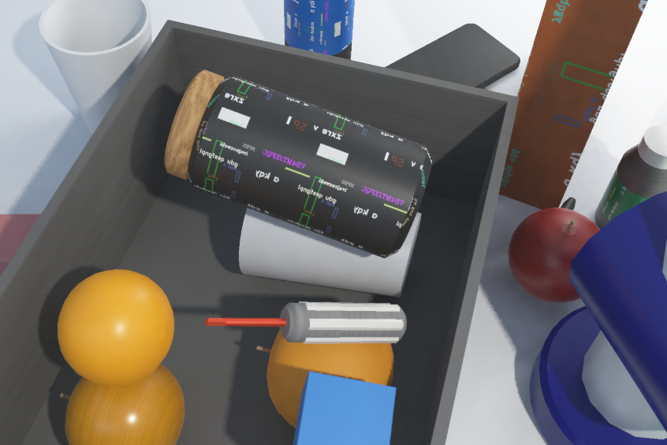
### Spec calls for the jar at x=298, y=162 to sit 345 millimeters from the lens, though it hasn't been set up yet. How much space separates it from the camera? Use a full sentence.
The jar at x=298, y=162 sits 450 millimeters from the camera.

